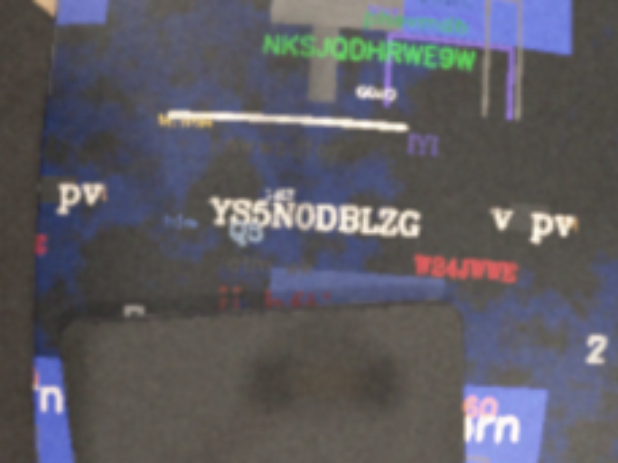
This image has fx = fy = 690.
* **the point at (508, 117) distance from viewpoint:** 248 millimetres
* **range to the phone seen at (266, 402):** 240 millimetres
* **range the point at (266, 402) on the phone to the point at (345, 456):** 35 millimetres
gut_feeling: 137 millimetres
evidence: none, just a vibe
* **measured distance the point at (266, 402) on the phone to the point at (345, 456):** 35 millimetres
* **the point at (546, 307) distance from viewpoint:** 248 millimetres
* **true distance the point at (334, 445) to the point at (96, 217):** 121 millimetres
